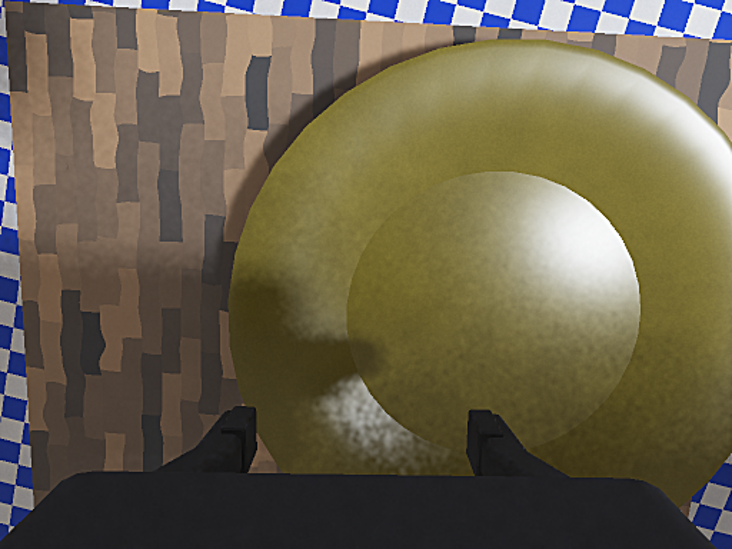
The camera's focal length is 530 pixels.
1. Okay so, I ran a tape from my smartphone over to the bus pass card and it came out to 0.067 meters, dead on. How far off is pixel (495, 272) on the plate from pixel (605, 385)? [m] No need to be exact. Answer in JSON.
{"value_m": 0.07}
